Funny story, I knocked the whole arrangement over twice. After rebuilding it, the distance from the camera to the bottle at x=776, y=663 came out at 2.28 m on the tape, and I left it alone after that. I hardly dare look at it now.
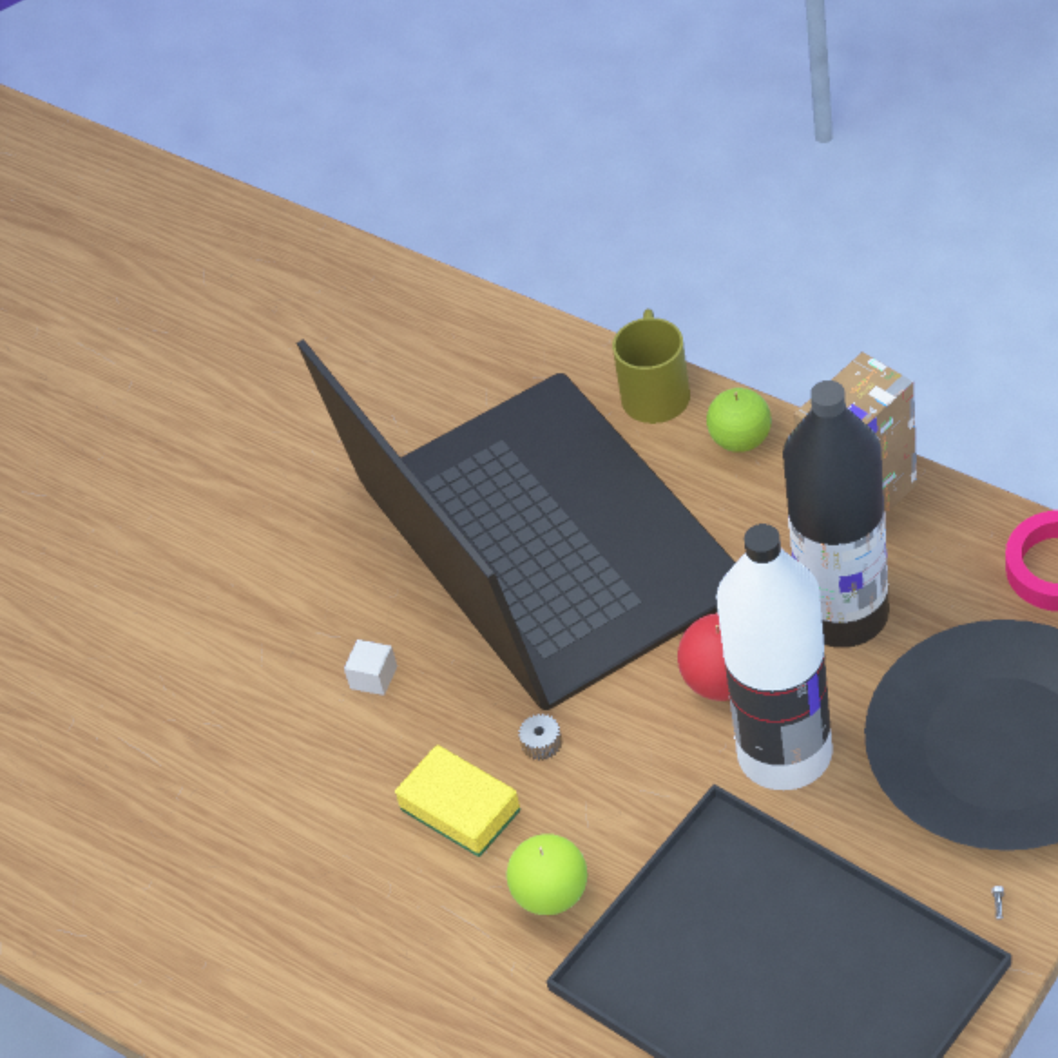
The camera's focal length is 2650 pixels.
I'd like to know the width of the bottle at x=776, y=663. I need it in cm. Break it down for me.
Depth: about 228.0 cm (given)
Opposite edges: (726, 661), (823, 652)
Span in the image = sqrt((823 - 726)^2 + (661 - 652)^2) = 97 px
Actual span = depth * span in the image / focal length = 228.0 * 97 / 2650 = 8.3 cm
